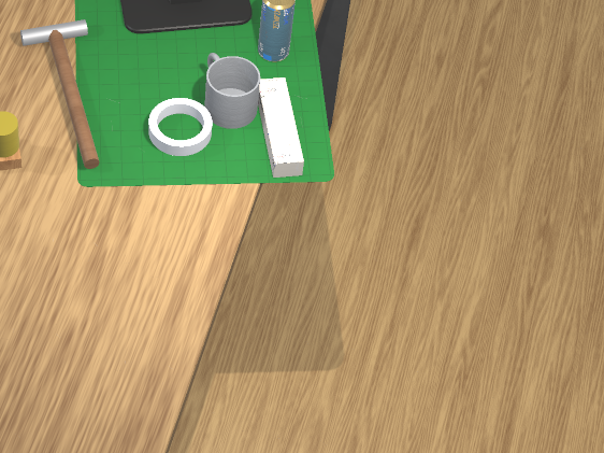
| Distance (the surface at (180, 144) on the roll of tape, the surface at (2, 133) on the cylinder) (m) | 0.28 |
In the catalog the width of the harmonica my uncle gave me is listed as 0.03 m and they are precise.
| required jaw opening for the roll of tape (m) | 0.1 |
